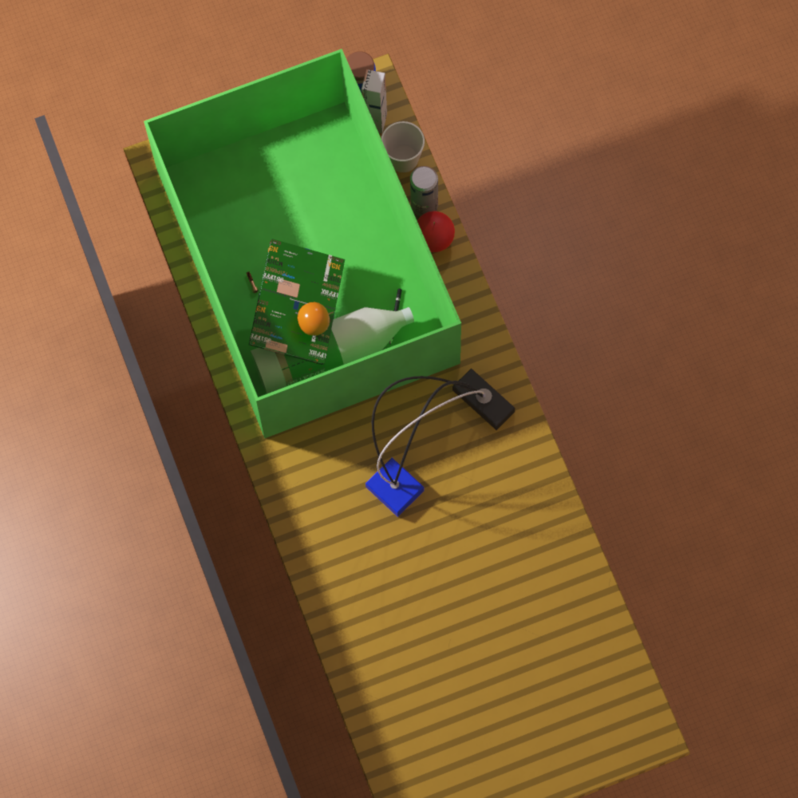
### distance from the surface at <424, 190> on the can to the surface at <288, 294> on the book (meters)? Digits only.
0.33

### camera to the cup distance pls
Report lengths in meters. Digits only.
4.75

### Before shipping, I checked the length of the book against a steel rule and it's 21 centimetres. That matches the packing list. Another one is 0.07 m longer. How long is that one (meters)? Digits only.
0.28

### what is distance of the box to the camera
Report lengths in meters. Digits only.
4.53

